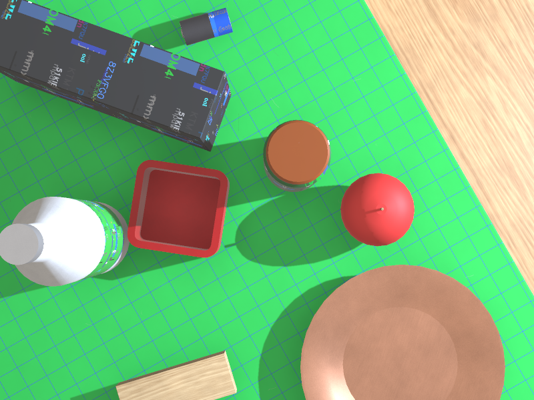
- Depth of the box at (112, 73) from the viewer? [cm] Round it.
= 85
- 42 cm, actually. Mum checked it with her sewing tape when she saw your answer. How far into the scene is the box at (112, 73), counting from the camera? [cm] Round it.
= 42
